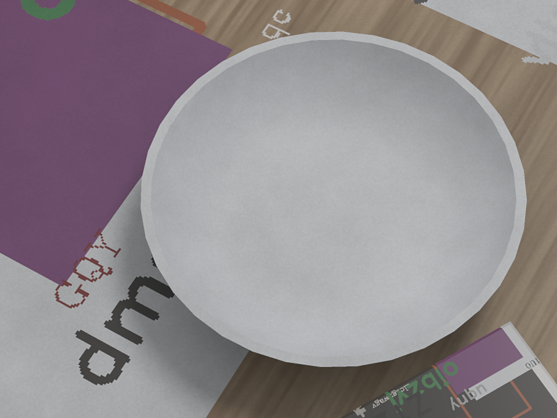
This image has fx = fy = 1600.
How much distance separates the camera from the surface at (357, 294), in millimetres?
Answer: 471 mm
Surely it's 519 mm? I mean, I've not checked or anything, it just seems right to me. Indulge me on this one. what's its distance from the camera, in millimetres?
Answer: 471 mm
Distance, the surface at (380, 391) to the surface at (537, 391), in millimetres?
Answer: 138 mm
